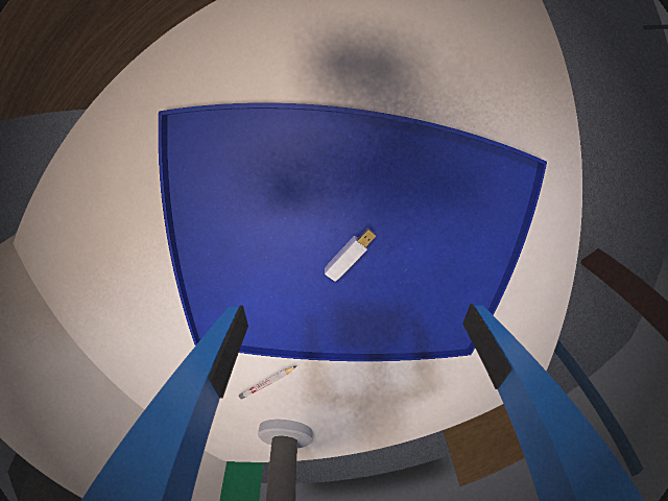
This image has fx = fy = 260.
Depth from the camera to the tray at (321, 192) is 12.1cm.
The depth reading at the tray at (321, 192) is 12.1cm.
